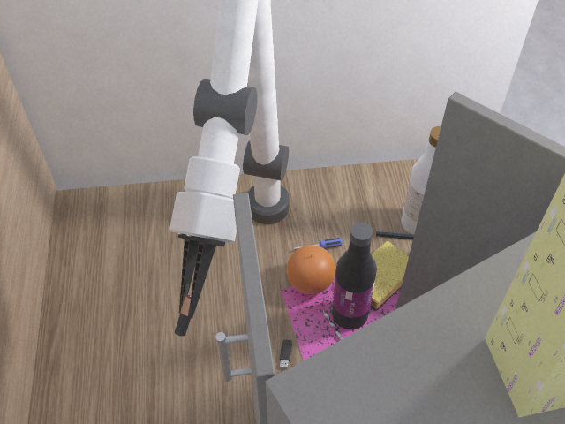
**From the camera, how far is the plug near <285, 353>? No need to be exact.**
43 in.

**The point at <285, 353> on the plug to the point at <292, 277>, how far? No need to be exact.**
5 in.

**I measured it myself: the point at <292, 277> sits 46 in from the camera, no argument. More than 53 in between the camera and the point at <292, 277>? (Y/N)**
N.

